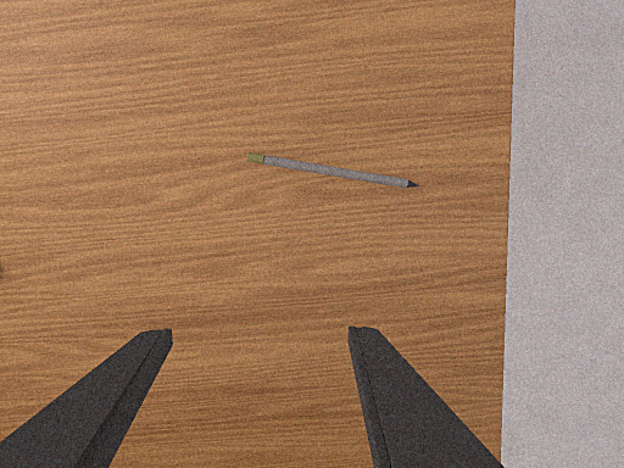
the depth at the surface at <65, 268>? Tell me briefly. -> That's 0.385m.
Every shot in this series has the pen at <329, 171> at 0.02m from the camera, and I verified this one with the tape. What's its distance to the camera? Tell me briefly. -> About 0.352m, going by the photo. Is 0.02m a typo?
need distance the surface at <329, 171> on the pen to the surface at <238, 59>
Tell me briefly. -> That's roughly 0.109m.
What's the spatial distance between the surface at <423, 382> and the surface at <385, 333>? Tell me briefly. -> Looks like 0.337m.
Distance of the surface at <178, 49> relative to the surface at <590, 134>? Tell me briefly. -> My estimate is 0.967m.
